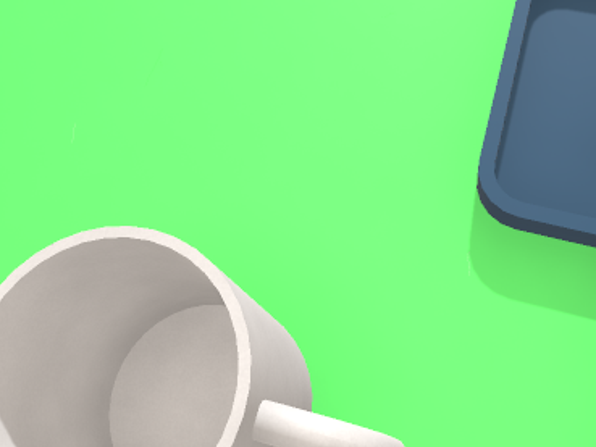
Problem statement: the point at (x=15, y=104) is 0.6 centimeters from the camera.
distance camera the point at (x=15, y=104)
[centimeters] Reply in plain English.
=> I think there's been a mix-up: it looks like 33.4 centimeters, not 0.6 centimeters.
